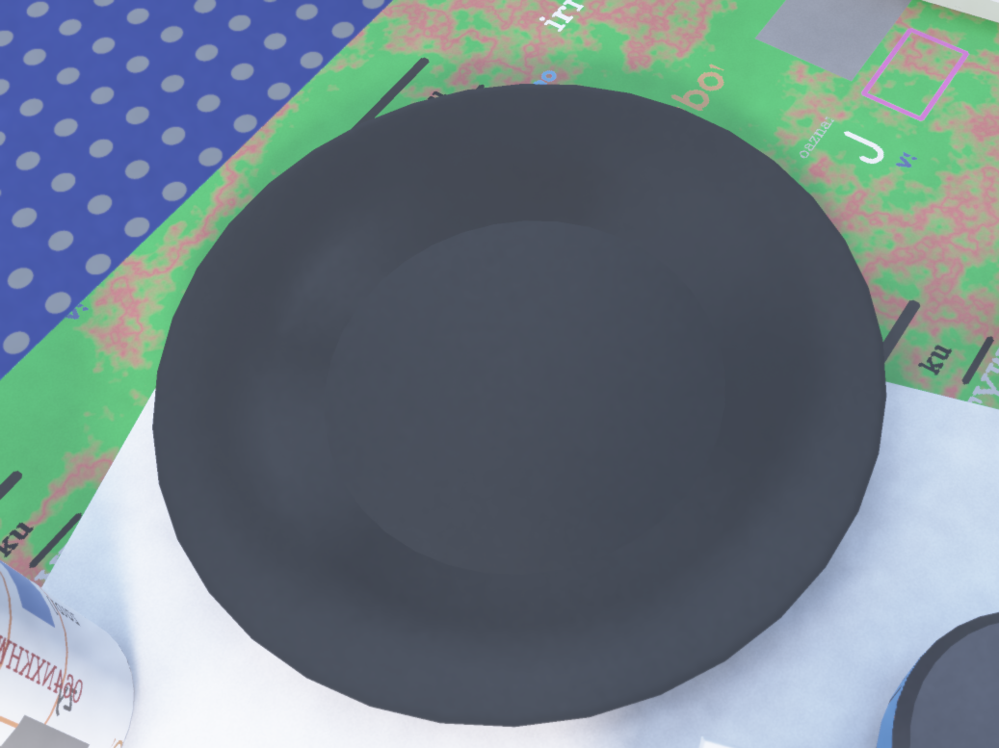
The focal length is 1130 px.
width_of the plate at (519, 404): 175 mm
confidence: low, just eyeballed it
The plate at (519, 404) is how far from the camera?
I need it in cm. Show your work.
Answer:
Real size ≈ 24.5 cm
Opposite edges: (154, 447), (883, 363)
Size in pixels = √((883 − 154)² + (447 − 363)²) = 734 px
Distance = focal length × real size ÷ size in pixels = 1130 × 24.5 ÷ 734 = 37.7 cm
